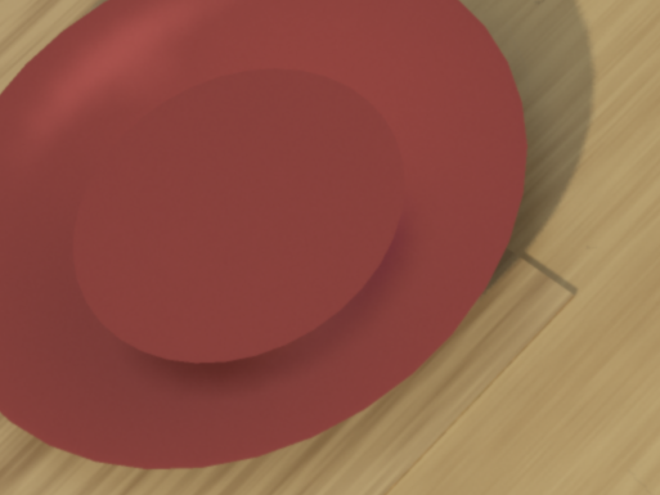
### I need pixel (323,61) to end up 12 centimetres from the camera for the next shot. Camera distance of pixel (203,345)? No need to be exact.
about 68 centimetres

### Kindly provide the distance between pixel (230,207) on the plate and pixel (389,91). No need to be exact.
about 6 centimetres

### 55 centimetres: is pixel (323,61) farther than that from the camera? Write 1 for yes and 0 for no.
1

